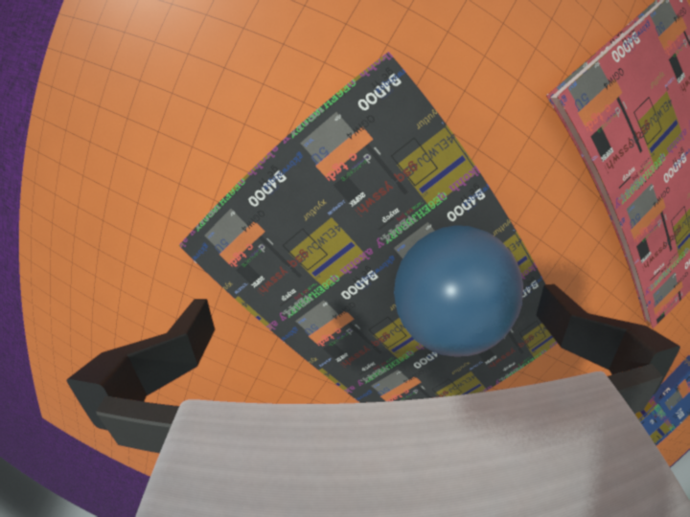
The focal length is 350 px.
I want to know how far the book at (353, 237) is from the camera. ~0.16 meters
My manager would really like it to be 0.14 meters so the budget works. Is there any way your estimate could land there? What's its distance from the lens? ~0.16 meters
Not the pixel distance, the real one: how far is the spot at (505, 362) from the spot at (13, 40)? ~1.66 meters
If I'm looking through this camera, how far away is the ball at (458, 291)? ~0.11 meters
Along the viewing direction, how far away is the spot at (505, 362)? ~0.19 meters
